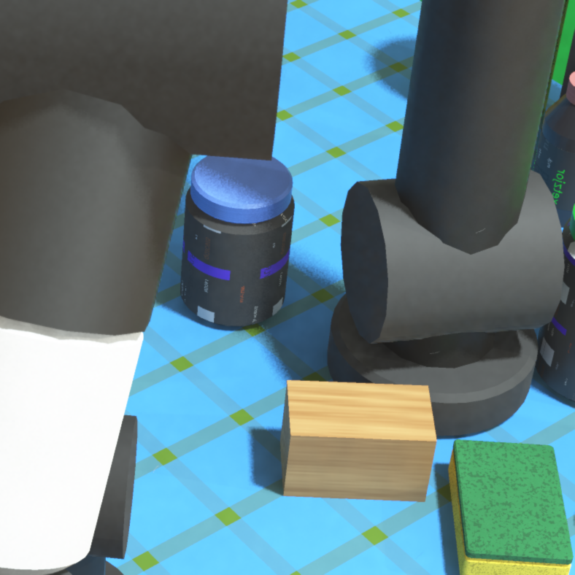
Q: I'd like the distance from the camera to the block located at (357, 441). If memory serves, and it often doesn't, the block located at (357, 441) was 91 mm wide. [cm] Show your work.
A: True span: about 8.8 cm
Edge pixels: (280, 438), (435, 444)
Span in the image = sqrt((435 - 280)^2 + (444 - 438)^2) = 155 px
Focal length: about 1760 px
Distance = focal length * true span / span in the image = 1760 * 8.8 / 155 = 99.9 cm
